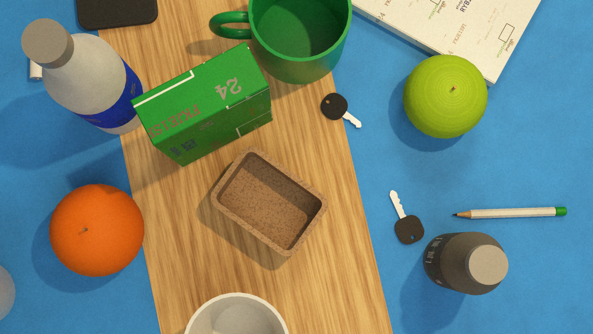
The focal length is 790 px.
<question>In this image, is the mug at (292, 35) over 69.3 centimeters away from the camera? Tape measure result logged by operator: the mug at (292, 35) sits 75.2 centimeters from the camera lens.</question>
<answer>Yes</answer>
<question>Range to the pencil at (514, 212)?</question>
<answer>About 73.6 centimeters</answer>
